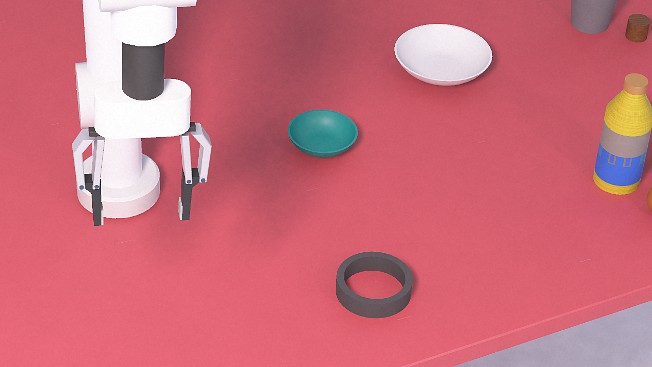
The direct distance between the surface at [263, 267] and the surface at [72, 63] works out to 1.7 feet.
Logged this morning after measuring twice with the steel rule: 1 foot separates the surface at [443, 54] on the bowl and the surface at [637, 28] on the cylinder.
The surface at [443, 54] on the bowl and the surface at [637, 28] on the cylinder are 1 foot apart.
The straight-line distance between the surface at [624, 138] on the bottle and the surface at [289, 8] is 2.1 feet.
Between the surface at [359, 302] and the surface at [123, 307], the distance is 1 foot.
